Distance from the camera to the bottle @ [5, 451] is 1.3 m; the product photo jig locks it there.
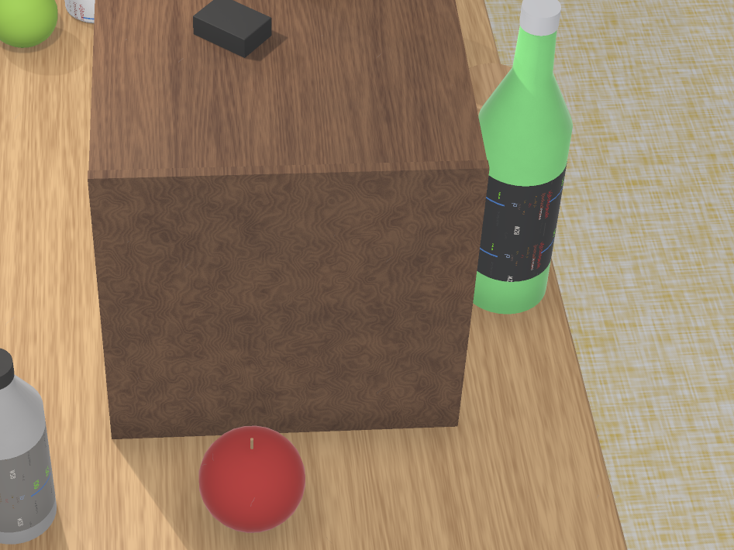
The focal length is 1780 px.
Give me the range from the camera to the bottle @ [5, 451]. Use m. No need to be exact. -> 1.3 m.
